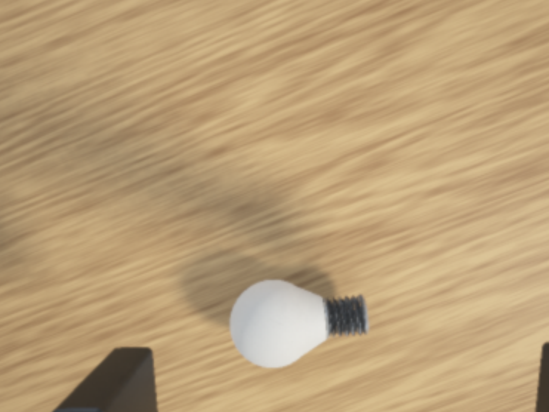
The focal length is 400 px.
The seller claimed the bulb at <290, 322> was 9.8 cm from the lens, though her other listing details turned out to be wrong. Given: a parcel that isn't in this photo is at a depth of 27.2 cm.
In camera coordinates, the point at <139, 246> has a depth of 14.4 cm.
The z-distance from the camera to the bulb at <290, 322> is 11.8 cm.
